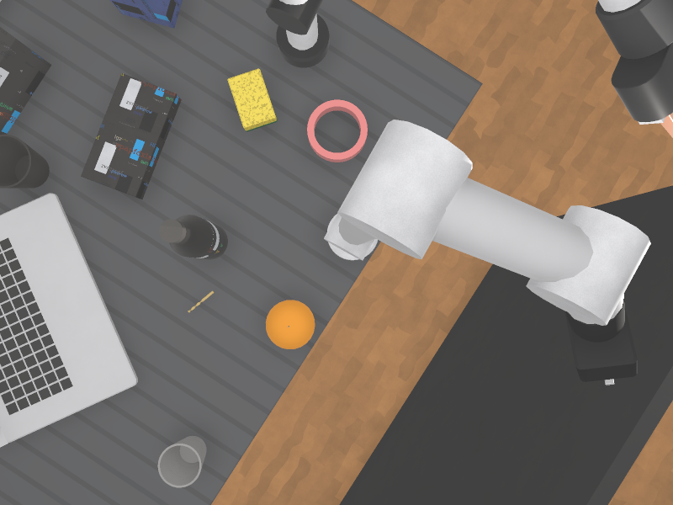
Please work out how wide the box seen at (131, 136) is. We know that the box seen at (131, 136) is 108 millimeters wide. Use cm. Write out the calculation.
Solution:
Real size = 10.8 cm, as given
So the width is 10.8 cm.
